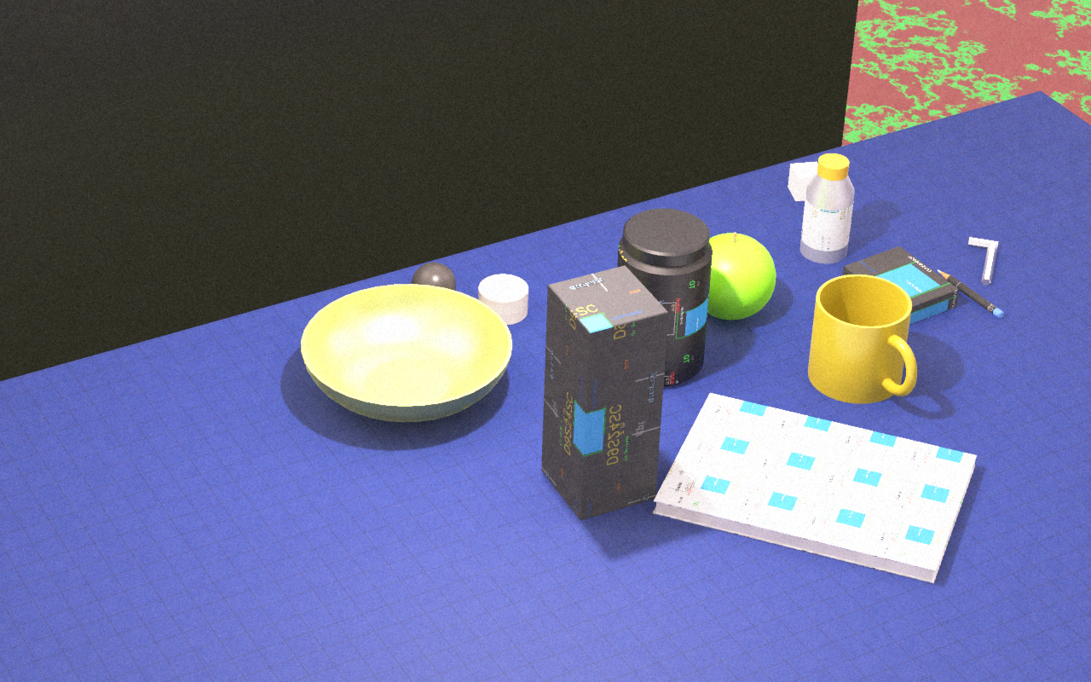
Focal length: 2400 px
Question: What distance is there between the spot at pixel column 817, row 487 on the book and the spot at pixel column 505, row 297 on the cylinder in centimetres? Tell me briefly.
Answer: Straight line: 37 cm.

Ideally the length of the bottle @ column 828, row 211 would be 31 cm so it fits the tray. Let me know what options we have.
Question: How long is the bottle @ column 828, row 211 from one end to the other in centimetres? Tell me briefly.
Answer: around 11 cm

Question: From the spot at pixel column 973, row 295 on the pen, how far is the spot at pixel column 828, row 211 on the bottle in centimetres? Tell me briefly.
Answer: Approximately 16 cm.

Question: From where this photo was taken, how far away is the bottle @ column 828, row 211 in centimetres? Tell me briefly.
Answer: About 233 cm from the camera.

